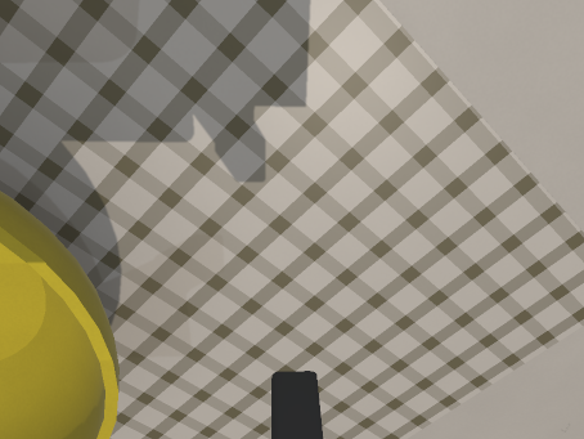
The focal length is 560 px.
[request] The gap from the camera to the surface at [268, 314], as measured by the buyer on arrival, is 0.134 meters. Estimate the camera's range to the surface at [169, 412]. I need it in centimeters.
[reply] 15
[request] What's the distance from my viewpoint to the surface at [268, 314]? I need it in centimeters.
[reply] 13.4
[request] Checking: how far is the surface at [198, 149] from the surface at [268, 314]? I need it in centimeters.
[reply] 4.5
